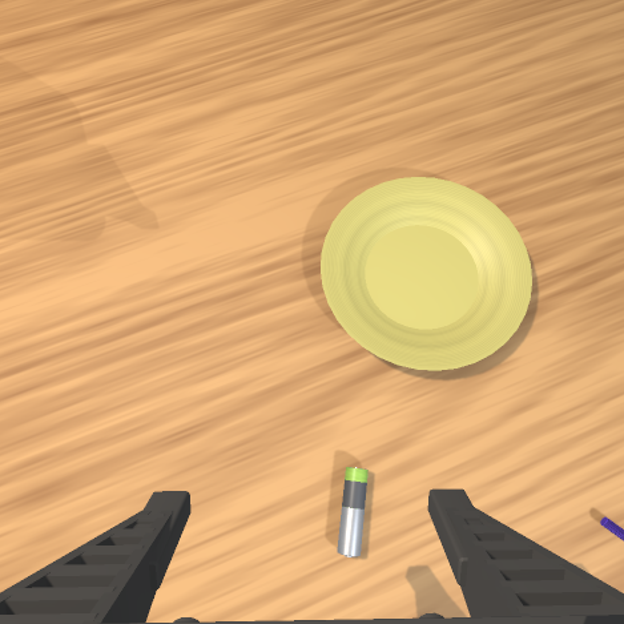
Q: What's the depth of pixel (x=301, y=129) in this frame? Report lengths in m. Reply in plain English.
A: Roughly 0.386 m from the viewpoint.
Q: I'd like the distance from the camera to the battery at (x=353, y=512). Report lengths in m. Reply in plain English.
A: Roughly 0.274 m from the viewpoint.
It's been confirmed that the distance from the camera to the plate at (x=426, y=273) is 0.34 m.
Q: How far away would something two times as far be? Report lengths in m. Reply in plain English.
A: That comes to 0.68 m.
